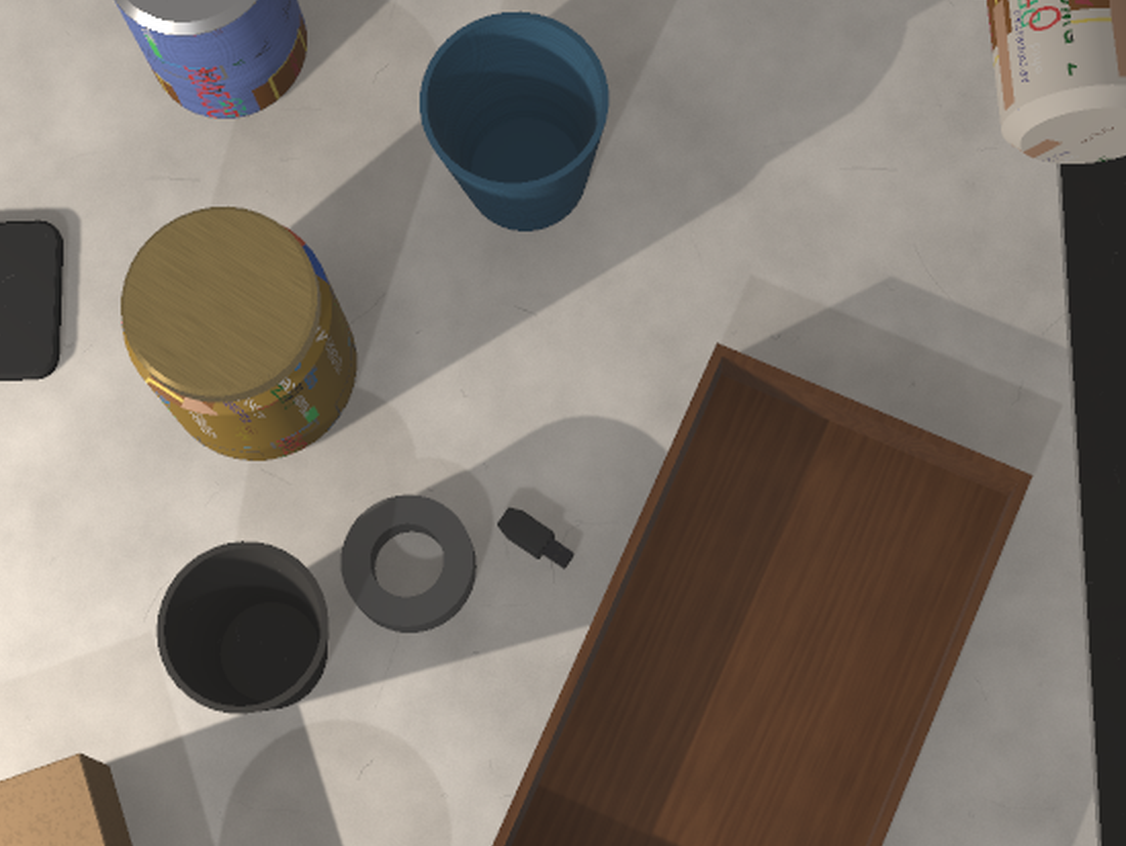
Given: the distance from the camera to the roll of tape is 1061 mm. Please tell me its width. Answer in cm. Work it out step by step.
Depth = 106.1 cm (your figure)
Endpoints: (361, 515), (458, 612)
Size in the image = √((458 − 361)² + (612 − 515)²) = 137 px
Focal length ≈ 2450 px
Actual size = depth × size in the image ÷ focal length = 106.1 × 137 ÷ 2450 = 5.9 cm
